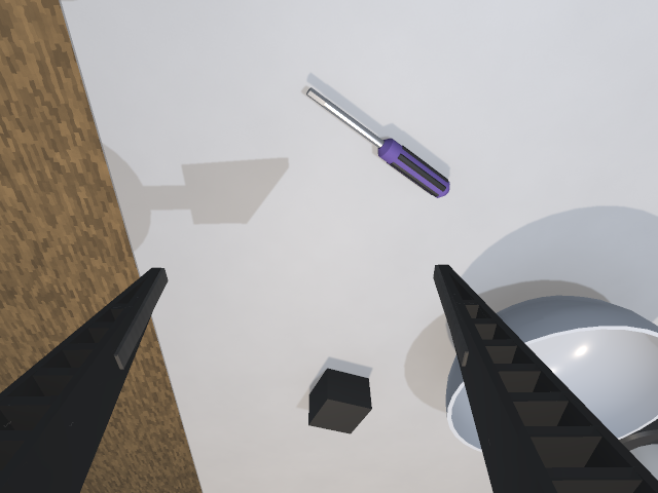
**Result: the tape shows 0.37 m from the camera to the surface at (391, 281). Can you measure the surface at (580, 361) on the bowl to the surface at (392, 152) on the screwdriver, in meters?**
0.306 m.

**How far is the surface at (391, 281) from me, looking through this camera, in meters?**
0.37 m.

